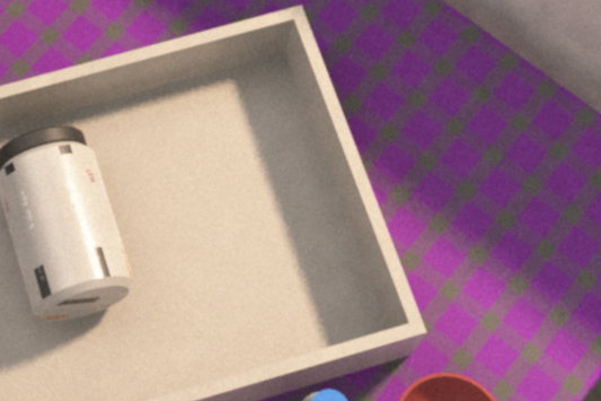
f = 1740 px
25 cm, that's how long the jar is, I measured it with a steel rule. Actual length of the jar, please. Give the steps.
Actual size ~ 25.0 cm, as given
No estimate is needed, so the answer is 25.0 cm.
